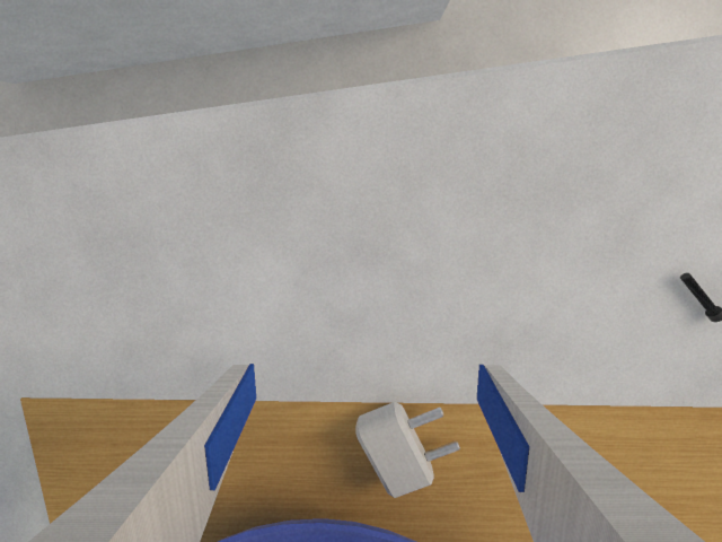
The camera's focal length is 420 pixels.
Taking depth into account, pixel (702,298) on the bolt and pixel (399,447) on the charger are 142 mm apart.
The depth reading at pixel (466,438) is 202 mm.
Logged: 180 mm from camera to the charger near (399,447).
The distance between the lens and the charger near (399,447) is 180 mm.
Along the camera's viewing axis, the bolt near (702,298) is 172 mm out.
